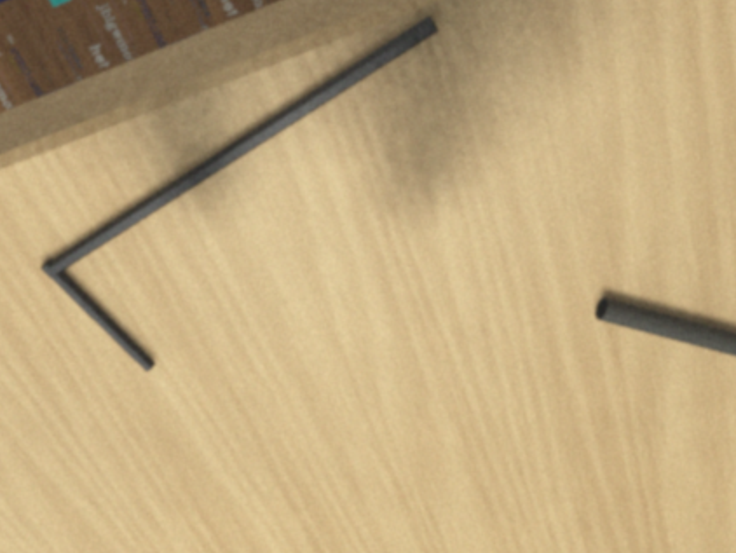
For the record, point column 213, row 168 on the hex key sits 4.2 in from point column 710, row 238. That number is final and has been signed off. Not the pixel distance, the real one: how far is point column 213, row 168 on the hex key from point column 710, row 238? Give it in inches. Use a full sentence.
From point column 213, row 168 on the hex key to point column 710, row 238 it is 4.2 in.
